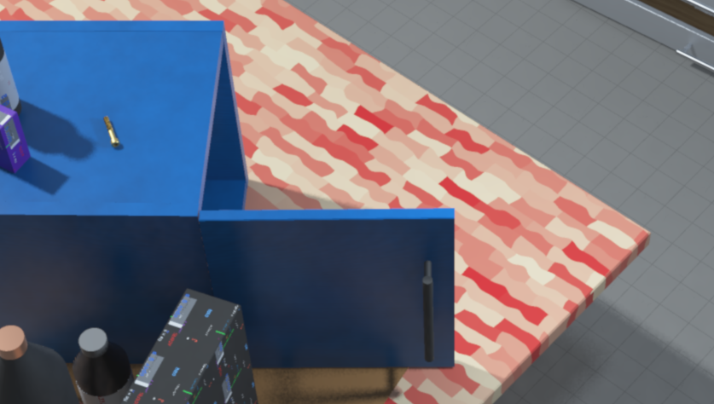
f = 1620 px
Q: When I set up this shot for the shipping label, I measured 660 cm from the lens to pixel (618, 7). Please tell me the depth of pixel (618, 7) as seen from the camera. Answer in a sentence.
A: It's 660 cm away.
